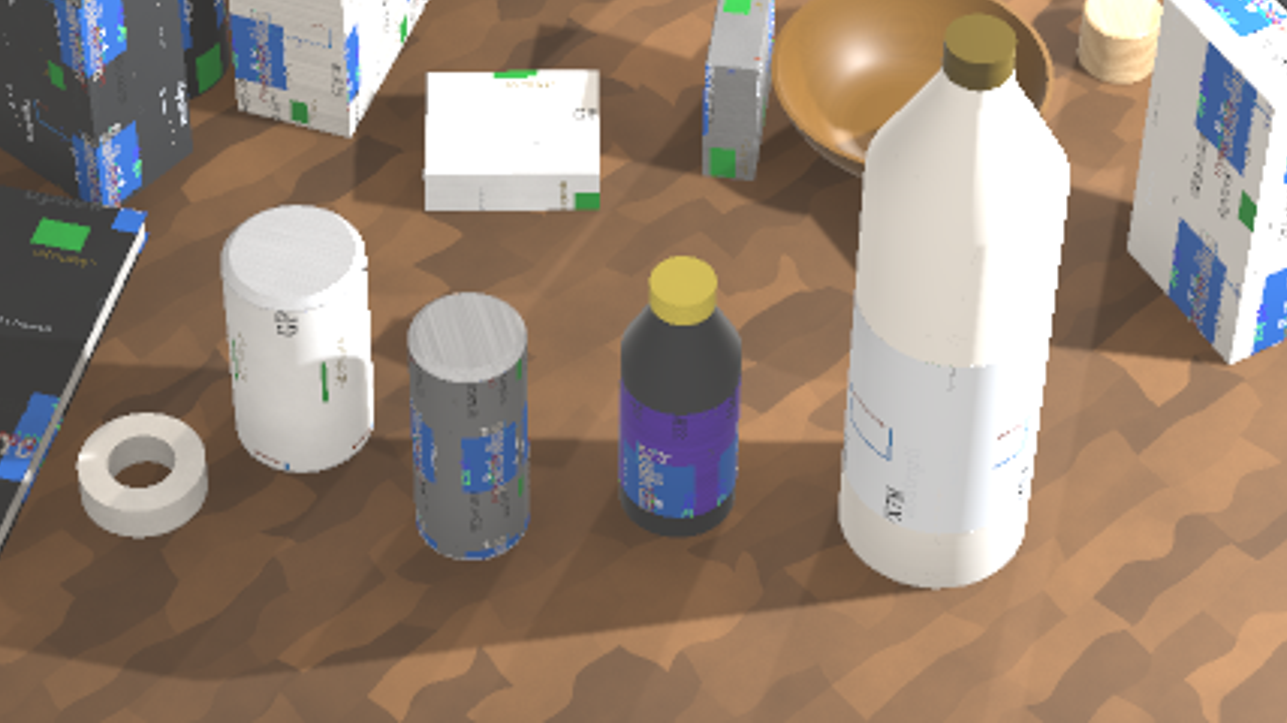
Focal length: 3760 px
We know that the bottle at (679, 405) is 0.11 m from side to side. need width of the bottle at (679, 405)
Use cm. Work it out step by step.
Actual size = 11.0 cm (as stated)
There's nothing to calculate: the width is 11.0 cm.
